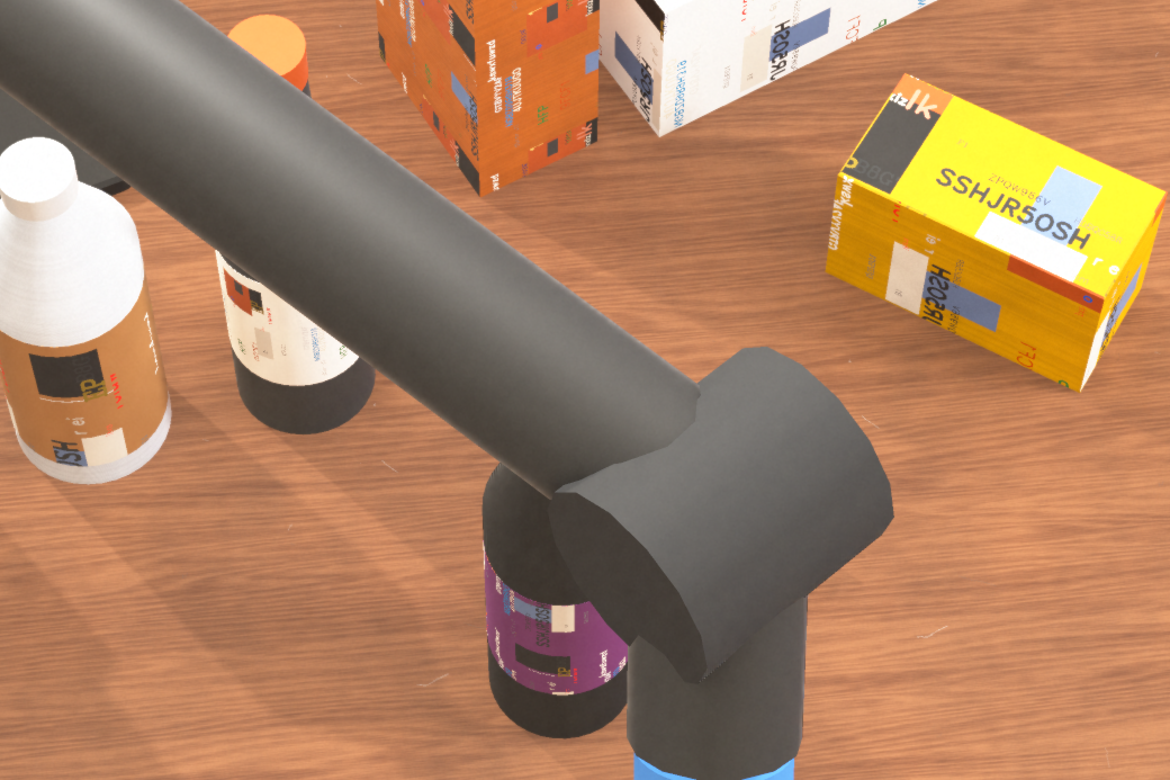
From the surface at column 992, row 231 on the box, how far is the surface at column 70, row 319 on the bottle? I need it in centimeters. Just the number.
38
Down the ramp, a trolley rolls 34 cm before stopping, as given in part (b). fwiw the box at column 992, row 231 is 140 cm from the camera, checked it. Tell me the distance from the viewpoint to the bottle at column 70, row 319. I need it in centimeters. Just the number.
131
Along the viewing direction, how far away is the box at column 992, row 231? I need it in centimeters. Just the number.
140
